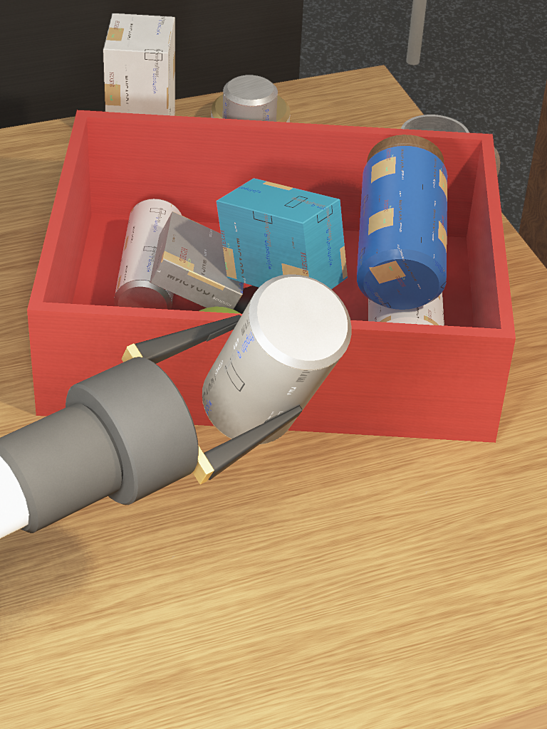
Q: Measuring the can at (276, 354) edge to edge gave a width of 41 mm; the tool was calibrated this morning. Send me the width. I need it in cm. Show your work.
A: Real size = 4.1 cm, as given
So the width is 4.1 cm.
